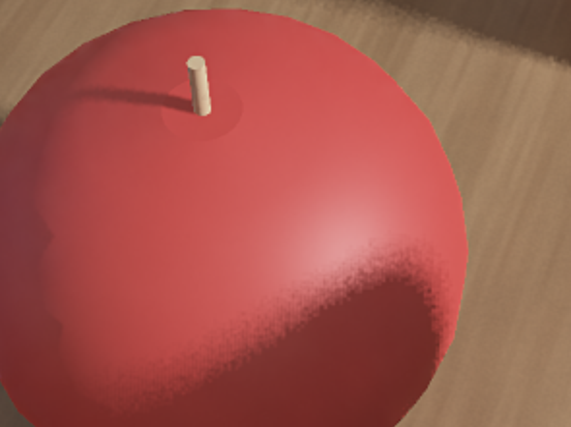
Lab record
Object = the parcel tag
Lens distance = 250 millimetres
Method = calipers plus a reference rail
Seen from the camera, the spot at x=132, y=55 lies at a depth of 214 millimetres.
